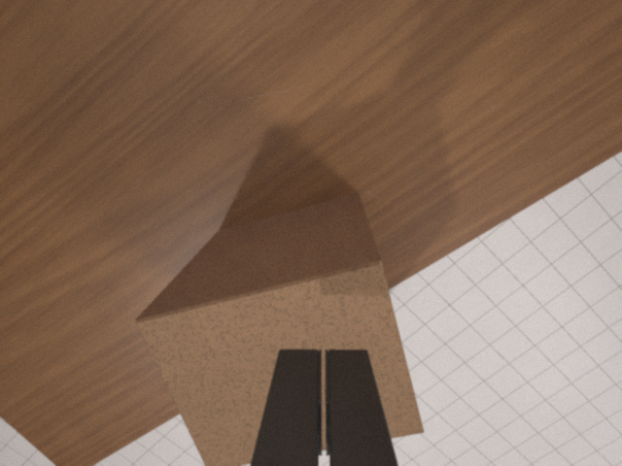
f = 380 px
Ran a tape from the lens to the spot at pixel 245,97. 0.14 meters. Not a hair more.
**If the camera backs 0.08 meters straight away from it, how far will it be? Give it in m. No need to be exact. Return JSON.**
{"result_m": 0.22}

